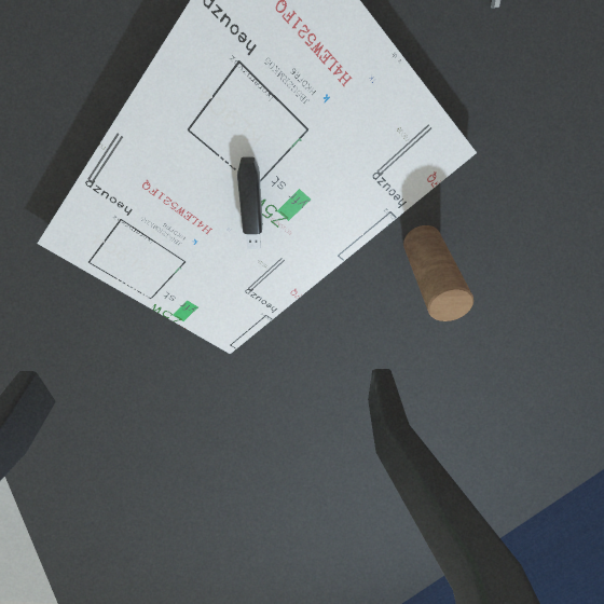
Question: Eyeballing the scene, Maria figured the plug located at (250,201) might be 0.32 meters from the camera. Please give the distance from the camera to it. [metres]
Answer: About 0.22 meters.

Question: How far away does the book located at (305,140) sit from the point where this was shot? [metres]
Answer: About 0.213 meters.

